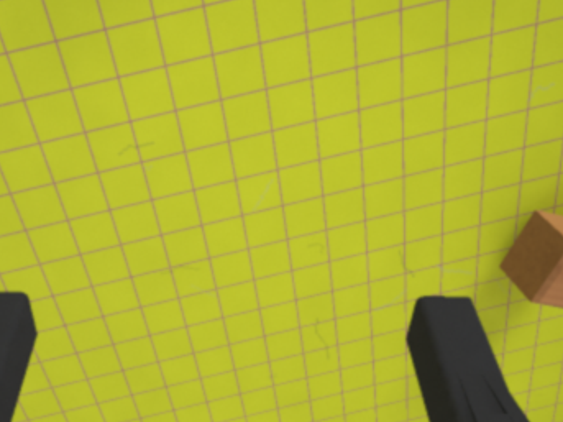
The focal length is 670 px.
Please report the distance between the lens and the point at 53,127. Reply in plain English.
167mm or so.
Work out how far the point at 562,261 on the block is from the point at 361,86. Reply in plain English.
Straight line: 79mm.
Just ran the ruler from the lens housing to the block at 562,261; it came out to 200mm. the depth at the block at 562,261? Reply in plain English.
The answer is 200mm.
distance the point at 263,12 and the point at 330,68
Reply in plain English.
23mm
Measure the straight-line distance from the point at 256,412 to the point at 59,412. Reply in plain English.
Straight line: 68mm.
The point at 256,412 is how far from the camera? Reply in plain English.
The camera is 234mm from the point at 256,412.
